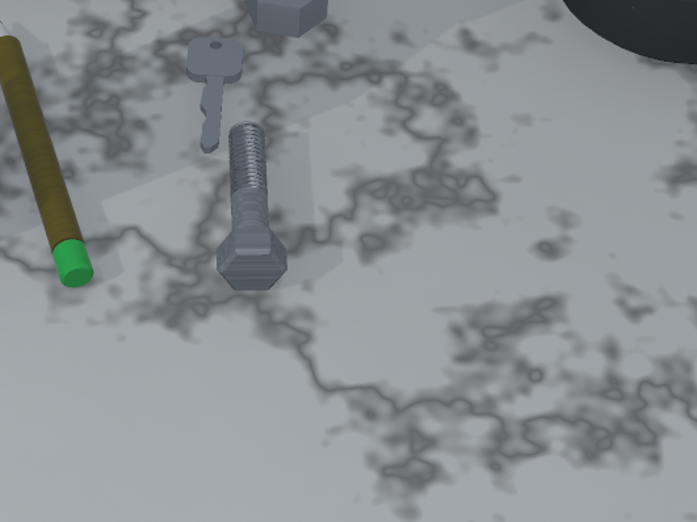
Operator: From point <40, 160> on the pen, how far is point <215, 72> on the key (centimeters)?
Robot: 7.5 centimetres
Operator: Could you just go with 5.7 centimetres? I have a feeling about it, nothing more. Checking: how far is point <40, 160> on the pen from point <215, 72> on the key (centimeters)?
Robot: 7.5 centimetres
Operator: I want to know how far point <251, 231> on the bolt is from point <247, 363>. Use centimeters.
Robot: 4.1 centimetres
